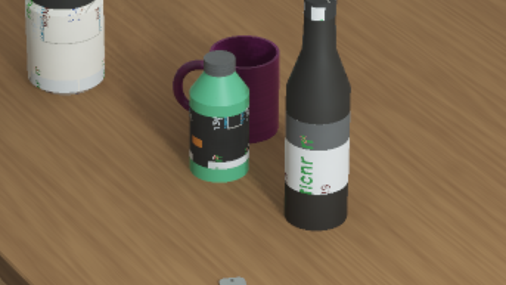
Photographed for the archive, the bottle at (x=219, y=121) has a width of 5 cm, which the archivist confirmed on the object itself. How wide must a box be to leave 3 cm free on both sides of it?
11 cm.

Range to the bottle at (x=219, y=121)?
241 cm.

